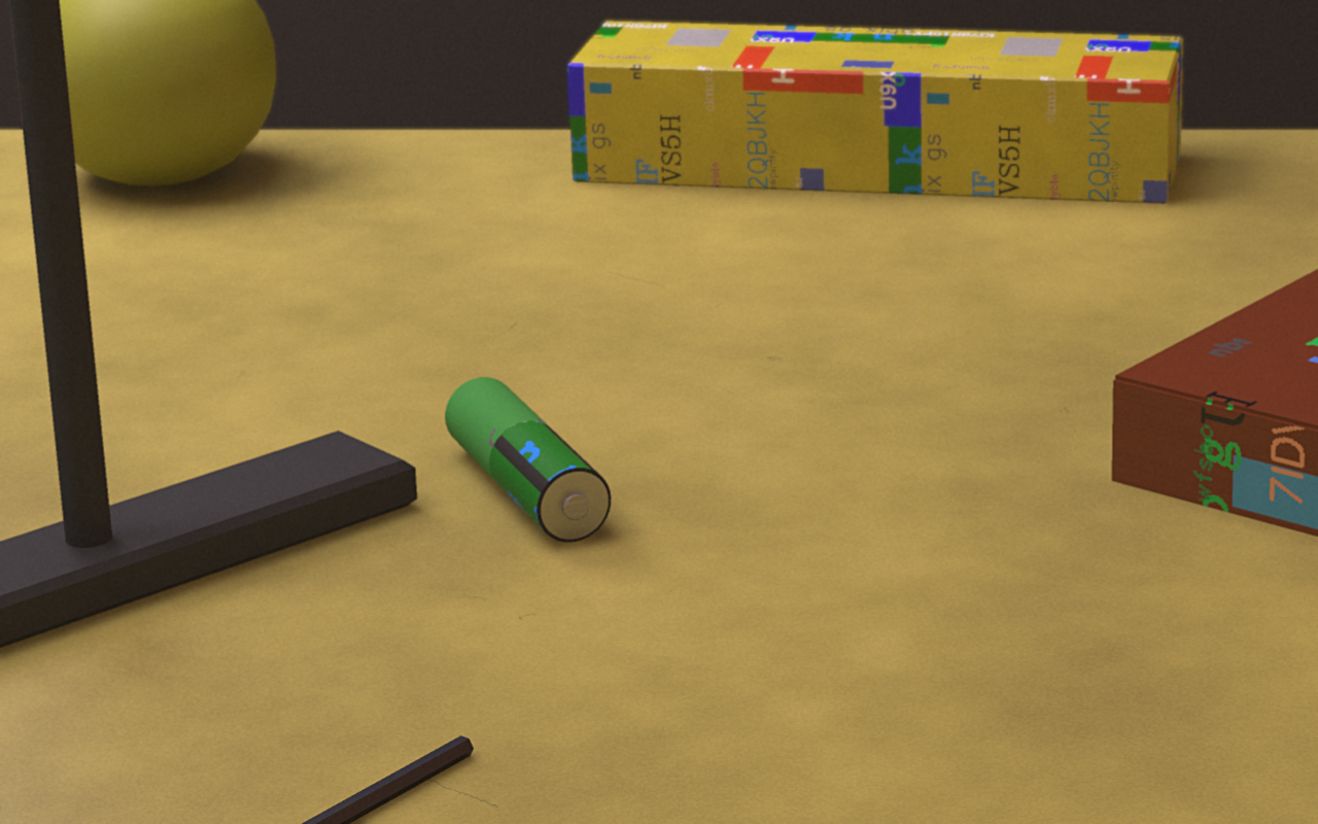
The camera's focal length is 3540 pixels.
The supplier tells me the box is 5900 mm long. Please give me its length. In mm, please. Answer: That 5900 mm doesn't fit this picture. I'd estimate 179 mm.
